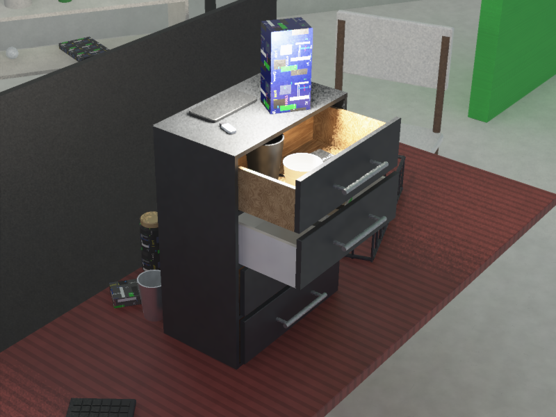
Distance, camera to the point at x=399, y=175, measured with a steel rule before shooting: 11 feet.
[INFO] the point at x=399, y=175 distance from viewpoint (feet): 11
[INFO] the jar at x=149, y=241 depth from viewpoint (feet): 10
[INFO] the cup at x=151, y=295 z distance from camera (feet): 9
